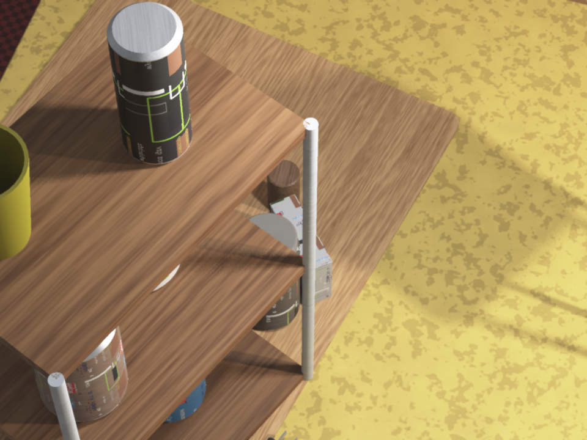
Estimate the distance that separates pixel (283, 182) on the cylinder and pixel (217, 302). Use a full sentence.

The distance from pixel (283, 182) on the cylinder to pixel (217, 302) is 28.4 cm.

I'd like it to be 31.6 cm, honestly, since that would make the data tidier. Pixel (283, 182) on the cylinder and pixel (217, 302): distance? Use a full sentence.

The distance from pixel (283, 182) on the cylinder to pixel (217, 302) is 28.4 cm.

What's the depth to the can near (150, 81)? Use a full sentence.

The camera sees the can near (150, 81) at a depth of 117.7 cm.

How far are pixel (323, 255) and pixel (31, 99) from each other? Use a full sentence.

Measured point to point, pixel (323, 255) and pixel (31, 99) are 40 cm apart.

